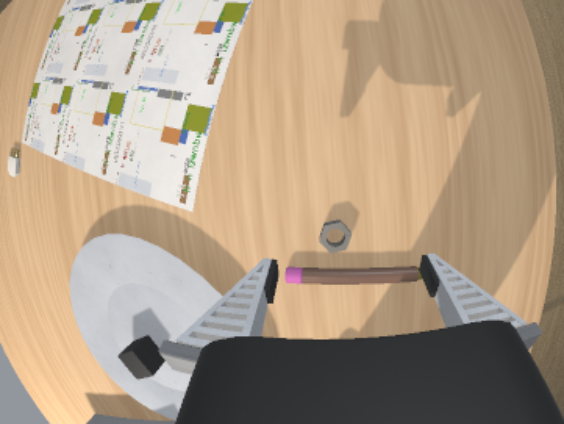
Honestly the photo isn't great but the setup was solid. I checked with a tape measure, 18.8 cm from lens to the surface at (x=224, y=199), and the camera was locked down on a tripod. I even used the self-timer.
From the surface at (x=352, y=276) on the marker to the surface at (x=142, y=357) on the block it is 19.9 cm.
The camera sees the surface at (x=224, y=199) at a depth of 18.8 cm.
